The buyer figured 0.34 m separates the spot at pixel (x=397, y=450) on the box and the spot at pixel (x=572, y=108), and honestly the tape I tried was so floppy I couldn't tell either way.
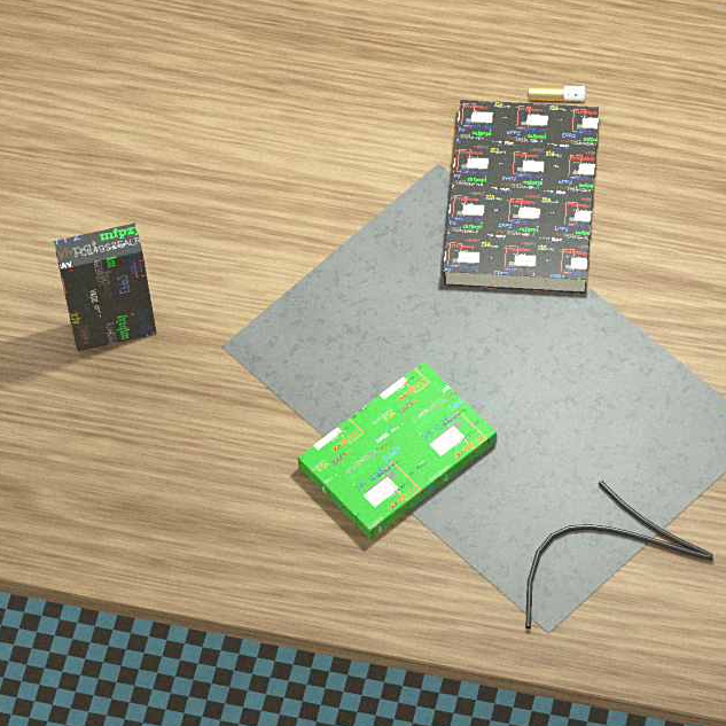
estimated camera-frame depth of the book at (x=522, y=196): 4.34 m
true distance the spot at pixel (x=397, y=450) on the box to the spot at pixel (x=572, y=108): 0.49 m
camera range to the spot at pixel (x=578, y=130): 4.39 m
